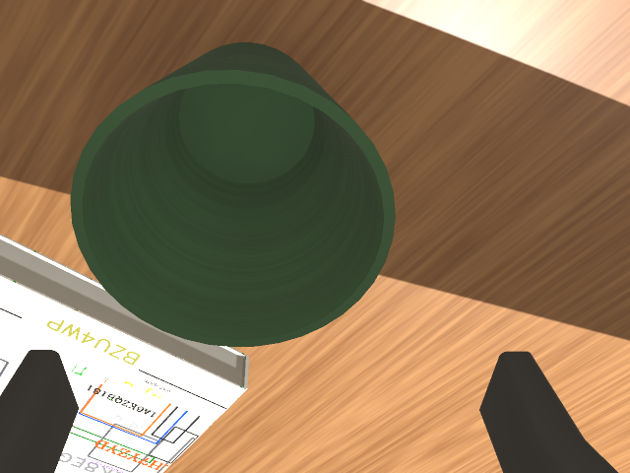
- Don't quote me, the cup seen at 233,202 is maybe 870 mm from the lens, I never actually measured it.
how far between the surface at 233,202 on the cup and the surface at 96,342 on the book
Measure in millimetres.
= 98
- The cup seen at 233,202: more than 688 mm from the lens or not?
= no
